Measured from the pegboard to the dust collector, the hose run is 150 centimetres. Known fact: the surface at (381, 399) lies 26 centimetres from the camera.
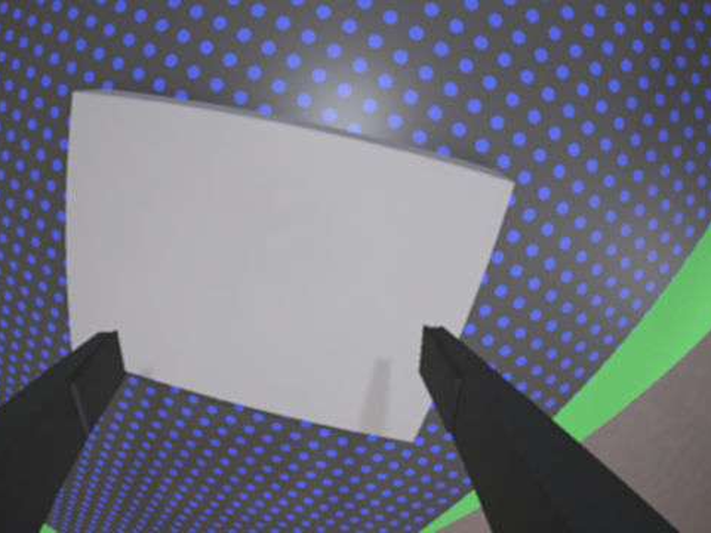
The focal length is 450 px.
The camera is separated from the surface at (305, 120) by 23.7 centimetres.
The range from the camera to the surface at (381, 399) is 26 centimetres.
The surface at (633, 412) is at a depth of 139.3 centimetres.
